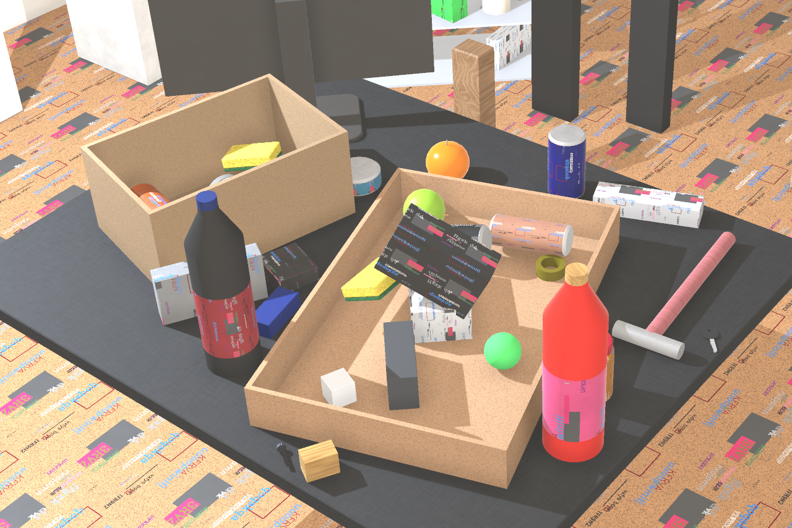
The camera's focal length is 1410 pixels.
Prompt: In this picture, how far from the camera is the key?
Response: 2.18 meters.

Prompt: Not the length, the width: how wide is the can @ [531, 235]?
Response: 0.05 meters.

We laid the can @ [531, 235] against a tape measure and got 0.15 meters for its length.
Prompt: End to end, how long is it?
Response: 0.15 meters.

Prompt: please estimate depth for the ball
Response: 2.28 meters.

